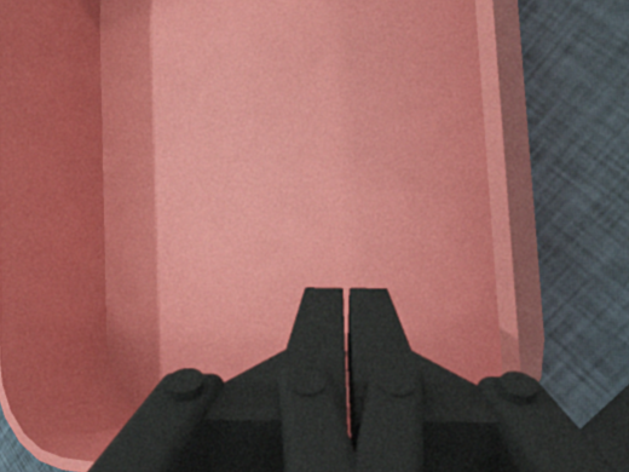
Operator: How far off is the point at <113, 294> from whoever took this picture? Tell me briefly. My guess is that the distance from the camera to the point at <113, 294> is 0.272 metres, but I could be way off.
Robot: Around 0.197 metres.
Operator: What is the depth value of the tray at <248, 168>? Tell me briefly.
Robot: It's 0.172 metres away.
